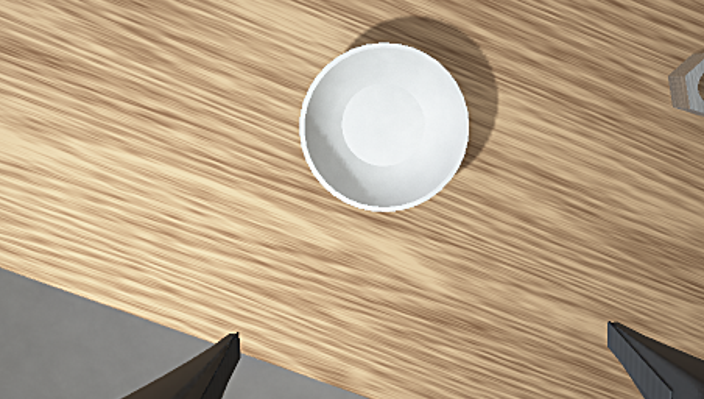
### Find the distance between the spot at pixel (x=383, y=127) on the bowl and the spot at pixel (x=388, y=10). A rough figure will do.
8 cm

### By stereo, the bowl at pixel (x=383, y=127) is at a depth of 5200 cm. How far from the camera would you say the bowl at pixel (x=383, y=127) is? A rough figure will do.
5200 cm can't be right. It looks like about 36 cm.

